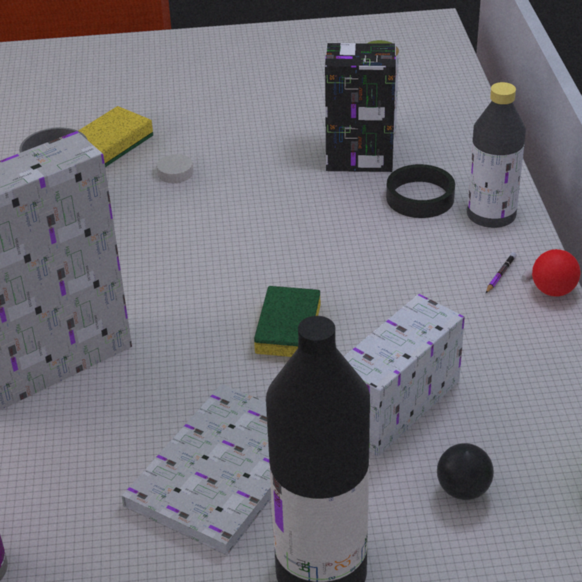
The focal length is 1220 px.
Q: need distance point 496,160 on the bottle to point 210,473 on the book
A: 555 millimeters
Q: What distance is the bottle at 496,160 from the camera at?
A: 1521 millimeters
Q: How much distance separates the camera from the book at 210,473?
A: 1253 millimeters
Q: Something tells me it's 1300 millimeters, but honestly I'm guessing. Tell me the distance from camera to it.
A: 1253 millimeters
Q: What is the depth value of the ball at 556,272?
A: 1441 millimeters
